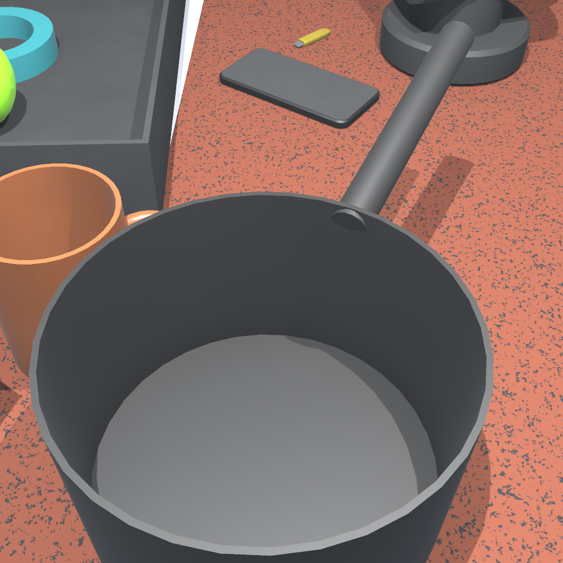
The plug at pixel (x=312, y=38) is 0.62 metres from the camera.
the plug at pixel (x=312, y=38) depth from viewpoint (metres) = 0.62
